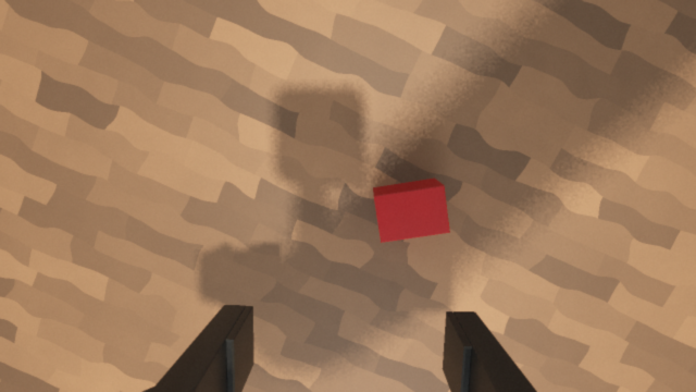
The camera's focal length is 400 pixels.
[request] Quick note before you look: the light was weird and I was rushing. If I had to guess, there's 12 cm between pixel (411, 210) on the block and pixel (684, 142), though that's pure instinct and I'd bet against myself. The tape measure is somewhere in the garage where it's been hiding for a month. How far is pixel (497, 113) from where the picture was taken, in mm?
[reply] 227
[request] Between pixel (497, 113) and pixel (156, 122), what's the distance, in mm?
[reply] 200
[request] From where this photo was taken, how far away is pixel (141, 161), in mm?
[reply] 242
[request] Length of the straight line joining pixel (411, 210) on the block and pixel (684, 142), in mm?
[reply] 162
